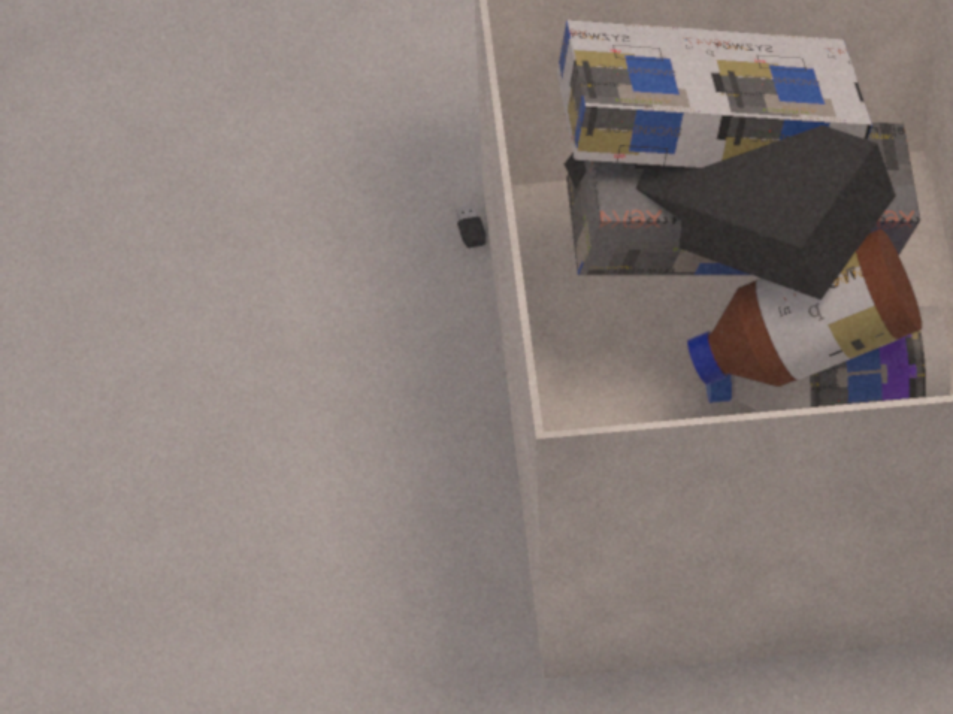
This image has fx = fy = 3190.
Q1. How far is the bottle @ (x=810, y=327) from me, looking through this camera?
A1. 1.87 m

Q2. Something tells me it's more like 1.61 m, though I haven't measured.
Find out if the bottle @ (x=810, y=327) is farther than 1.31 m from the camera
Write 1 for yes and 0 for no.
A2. 1

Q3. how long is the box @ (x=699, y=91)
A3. 0.18 m

